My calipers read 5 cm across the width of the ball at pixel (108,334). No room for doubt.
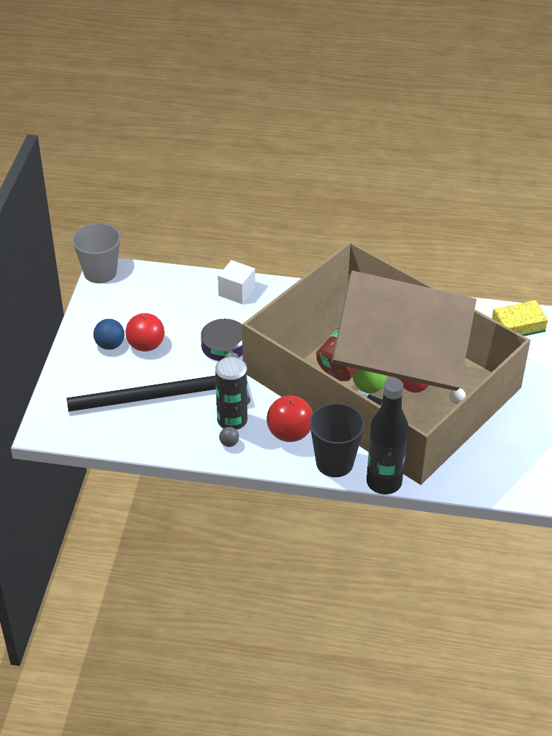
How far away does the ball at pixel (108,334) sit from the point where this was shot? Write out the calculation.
Actual size = 5.0 cm (from the question)
Edge pixels: (93, 334), (123, 334)
Apparent size = 123 - 93 = 30 px
Focal length ≈ 1340 px
Distance from the camera = focal length * actual size / apparent size = 1340 * 5.0 / 30 = 223.3 cm
